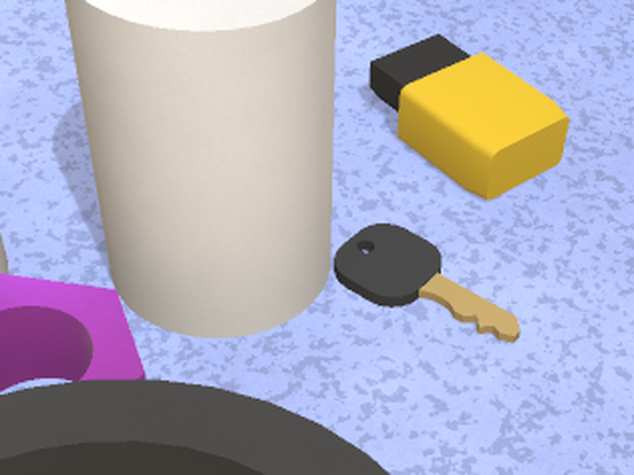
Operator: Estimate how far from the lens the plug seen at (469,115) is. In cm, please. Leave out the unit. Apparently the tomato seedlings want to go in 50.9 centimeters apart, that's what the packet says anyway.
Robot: 27.4
